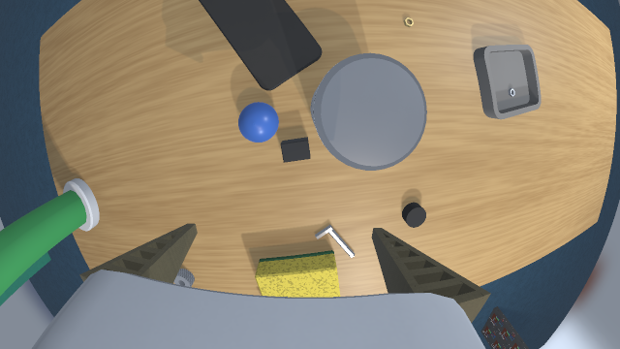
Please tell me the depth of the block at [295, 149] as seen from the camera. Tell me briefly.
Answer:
Its depth is about 22.7 cm.
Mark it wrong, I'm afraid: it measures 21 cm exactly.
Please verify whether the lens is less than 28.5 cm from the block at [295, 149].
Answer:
Yes.
